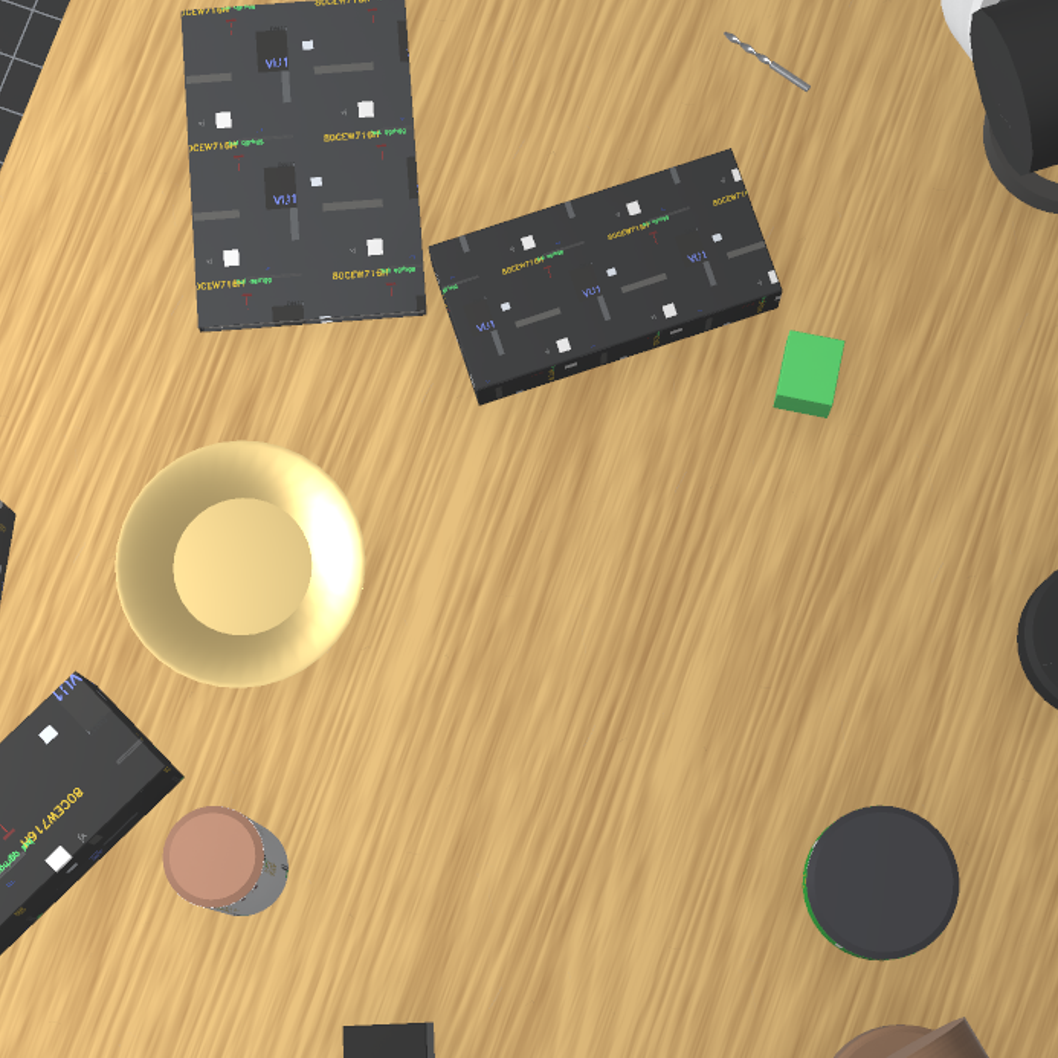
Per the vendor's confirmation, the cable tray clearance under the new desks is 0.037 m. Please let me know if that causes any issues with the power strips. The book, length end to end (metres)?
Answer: 0.2 m
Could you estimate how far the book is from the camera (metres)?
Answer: 1.65 m
